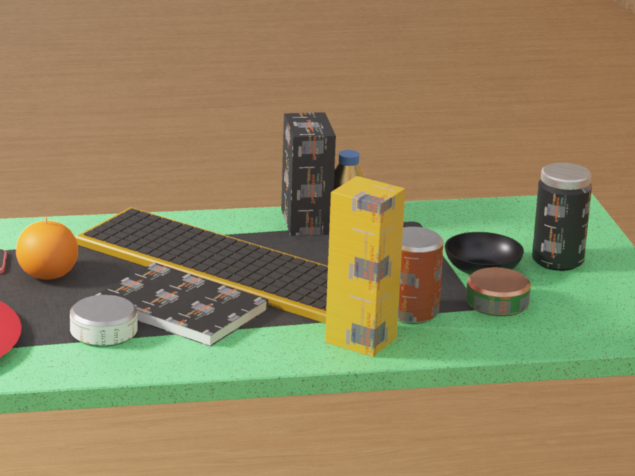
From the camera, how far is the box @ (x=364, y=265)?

2.31 metres

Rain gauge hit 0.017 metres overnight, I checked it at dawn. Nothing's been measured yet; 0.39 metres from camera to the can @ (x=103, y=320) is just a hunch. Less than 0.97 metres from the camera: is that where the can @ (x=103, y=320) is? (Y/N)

N

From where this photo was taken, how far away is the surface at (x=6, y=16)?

5.95 metres

